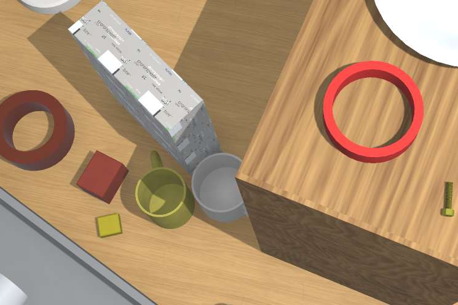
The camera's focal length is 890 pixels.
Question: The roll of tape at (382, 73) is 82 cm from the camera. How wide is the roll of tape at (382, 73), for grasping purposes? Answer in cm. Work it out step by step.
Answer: Distance ≈ 82.0 cm (as stated)
Endpoints: (323, 111), (423, 111)
Span in pixels = 423 - 323 = 100 px
Real span = distance * span in pixels / focal length = 82.0 * 100 / 890 = 9.2 cm
